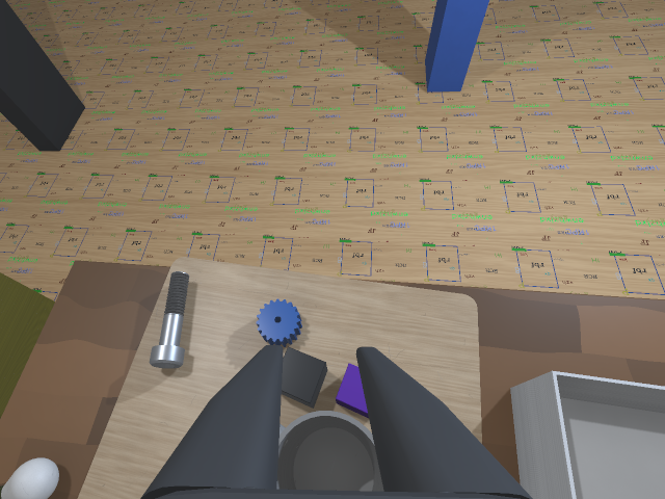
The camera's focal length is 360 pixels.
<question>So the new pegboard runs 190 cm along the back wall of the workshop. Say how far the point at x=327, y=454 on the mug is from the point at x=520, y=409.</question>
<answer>~16 cm.</answer>
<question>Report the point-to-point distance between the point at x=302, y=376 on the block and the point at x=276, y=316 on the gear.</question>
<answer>~6.6 cm.</answer>
